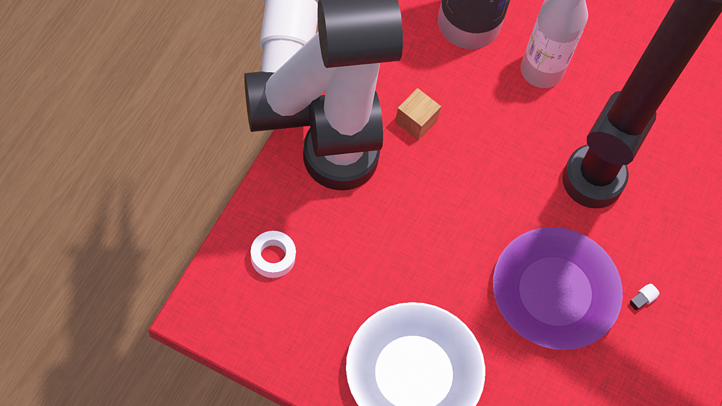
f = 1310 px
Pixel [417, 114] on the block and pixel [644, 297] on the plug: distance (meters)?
0.37 metres

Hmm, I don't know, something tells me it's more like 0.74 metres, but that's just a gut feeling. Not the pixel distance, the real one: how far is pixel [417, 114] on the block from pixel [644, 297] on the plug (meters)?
0.37 metres

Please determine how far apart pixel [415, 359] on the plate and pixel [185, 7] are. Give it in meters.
1.23 metres

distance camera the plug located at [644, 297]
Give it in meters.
1.63 metres

